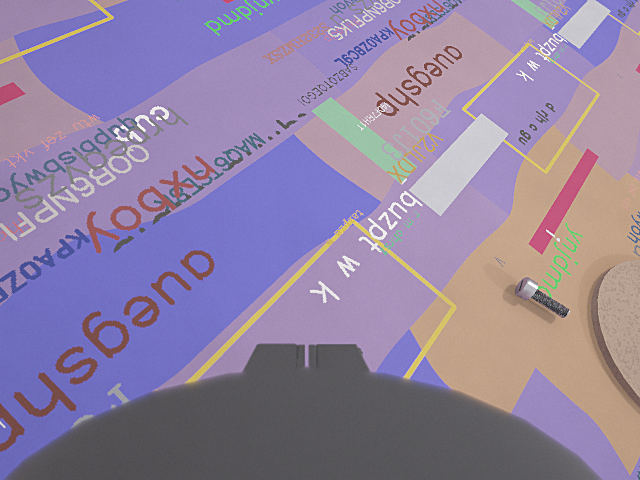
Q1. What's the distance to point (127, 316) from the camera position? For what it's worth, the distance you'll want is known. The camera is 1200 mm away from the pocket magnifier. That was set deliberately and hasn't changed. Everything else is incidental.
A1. 157 mm

